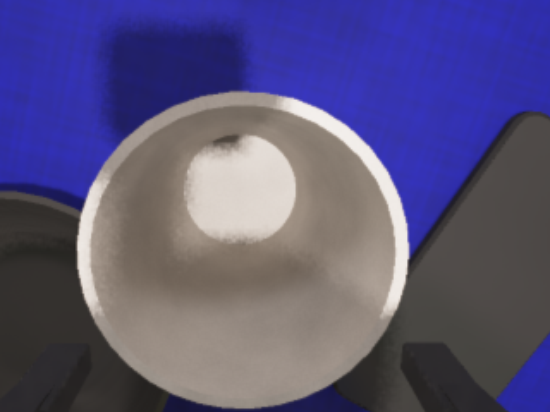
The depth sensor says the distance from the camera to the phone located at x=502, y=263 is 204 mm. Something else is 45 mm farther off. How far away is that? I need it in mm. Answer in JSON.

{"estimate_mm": 249}

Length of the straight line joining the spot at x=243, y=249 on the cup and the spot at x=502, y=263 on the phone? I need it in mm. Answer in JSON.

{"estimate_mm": 102}

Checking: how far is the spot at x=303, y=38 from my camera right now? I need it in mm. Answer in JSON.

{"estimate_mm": 188}

